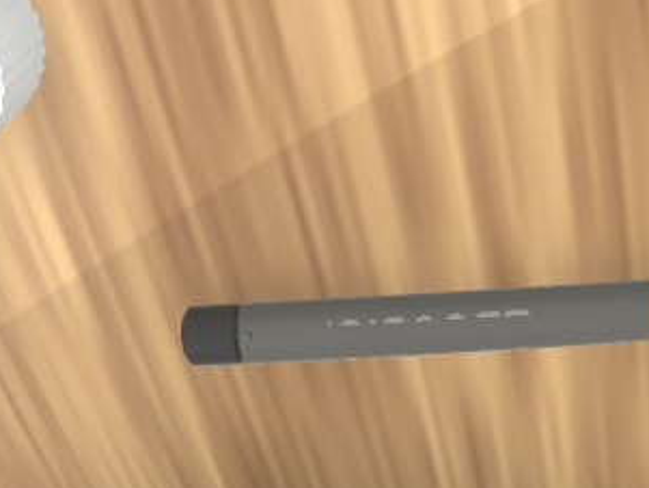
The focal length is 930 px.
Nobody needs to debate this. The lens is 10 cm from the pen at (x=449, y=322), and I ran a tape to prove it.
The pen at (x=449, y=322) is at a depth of 10 cm.
